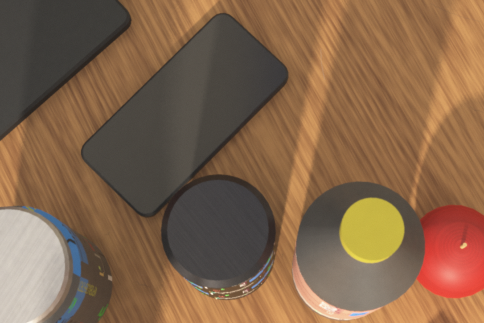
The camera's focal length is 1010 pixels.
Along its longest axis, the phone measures 146 mm.
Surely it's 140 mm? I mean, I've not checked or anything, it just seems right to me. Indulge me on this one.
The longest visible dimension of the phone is 146 mm.
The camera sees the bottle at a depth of 479 mm.
